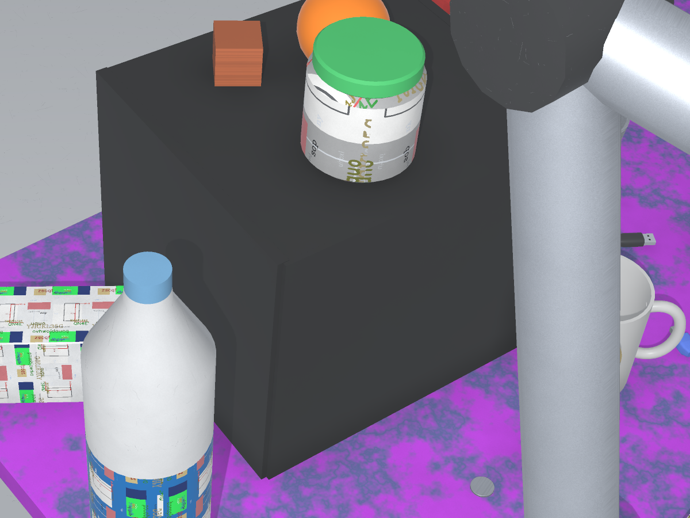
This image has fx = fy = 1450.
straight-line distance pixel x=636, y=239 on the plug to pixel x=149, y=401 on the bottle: 64 centimetres.
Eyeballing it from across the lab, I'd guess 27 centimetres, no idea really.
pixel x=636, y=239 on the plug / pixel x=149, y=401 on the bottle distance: 64 centimetres.
